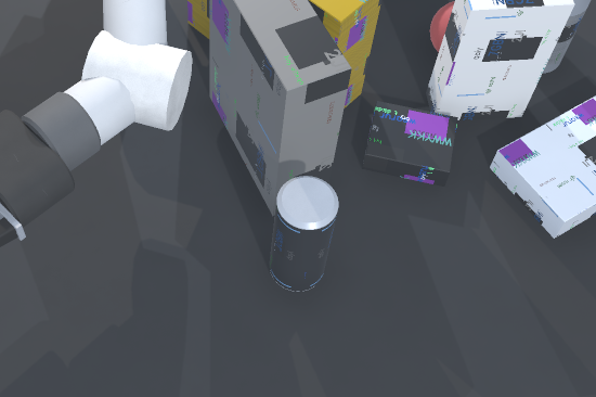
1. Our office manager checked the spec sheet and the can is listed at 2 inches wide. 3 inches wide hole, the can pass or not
yes
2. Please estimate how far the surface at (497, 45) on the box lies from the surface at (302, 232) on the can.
11 inches
